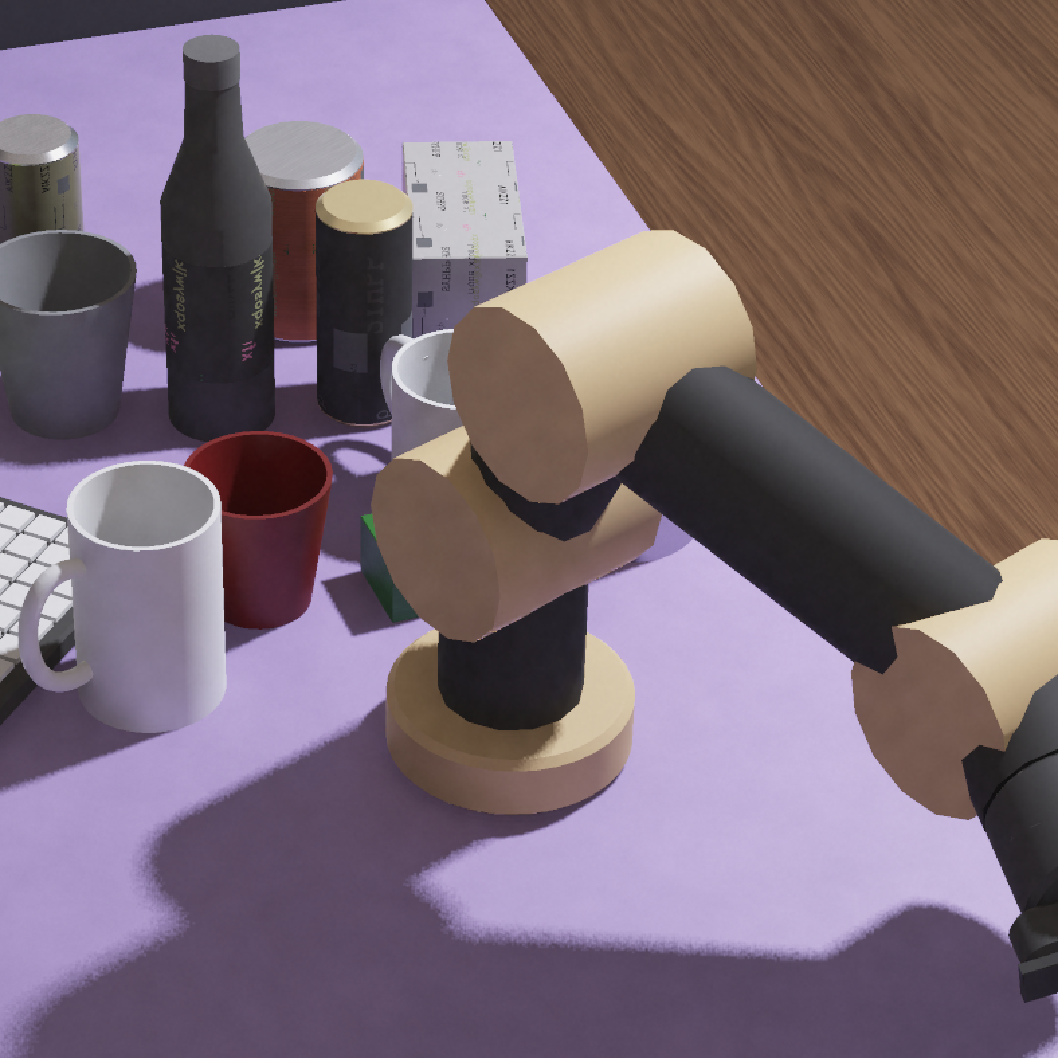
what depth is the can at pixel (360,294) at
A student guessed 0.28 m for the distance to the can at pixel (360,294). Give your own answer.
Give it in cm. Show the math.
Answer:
Real span ≈ 14.0 cm
Endpoints: (364, 180), (364, 426)
Apparent span = 426 - 180 = 246 px
Focal length ≈ 3500 px
Distance = focal length · real span / apparent span = 3500 · 14.0 / 246 = 199.2 cm
